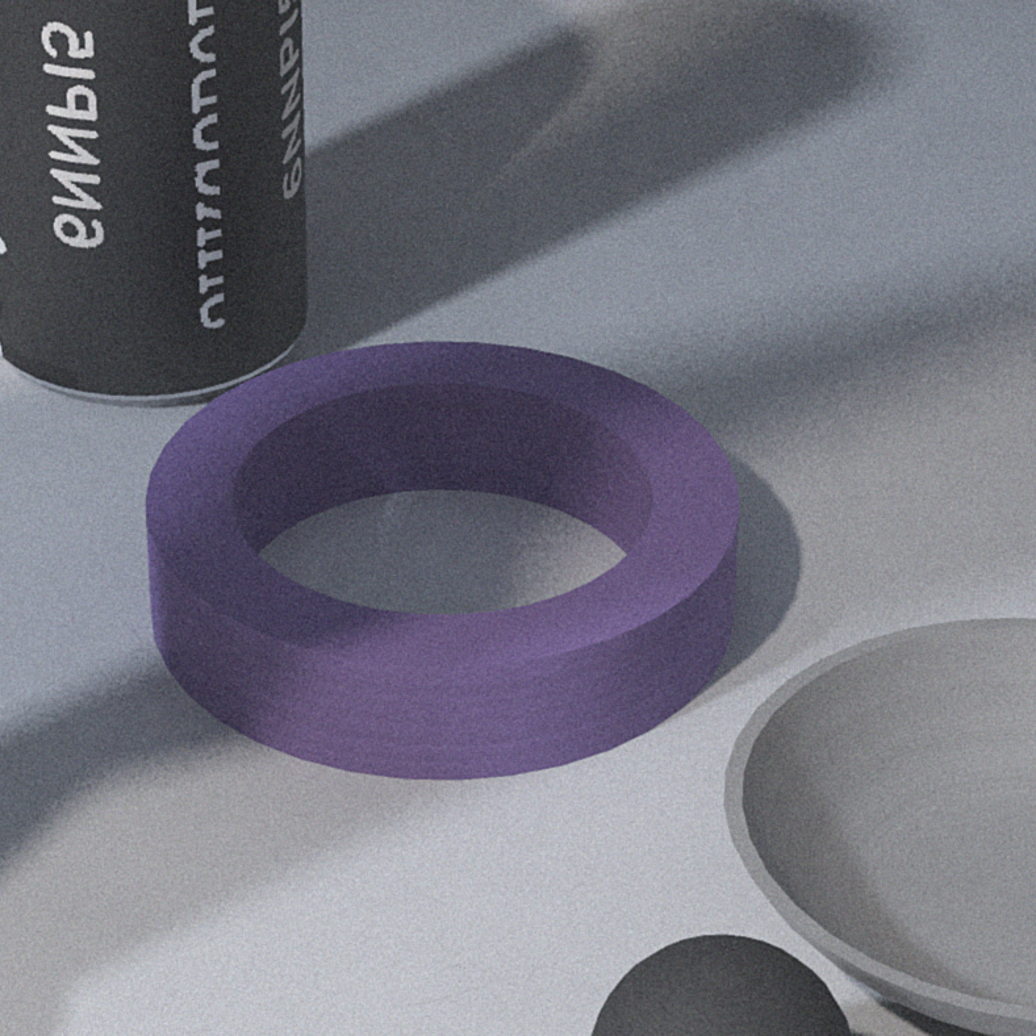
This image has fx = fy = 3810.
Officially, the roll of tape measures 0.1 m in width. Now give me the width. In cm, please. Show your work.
Physical size = 10.0 cm (your figure)
There's nothing to calculate: the width is 10.0 cm.
